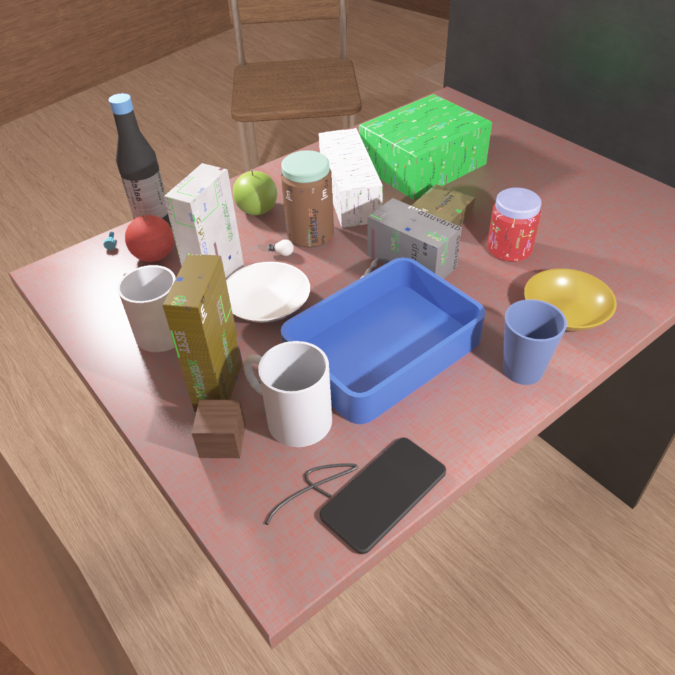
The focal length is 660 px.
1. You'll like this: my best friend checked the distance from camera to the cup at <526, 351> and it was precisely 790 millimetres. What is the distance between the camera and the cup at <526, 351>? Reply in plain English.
790 millimetres.
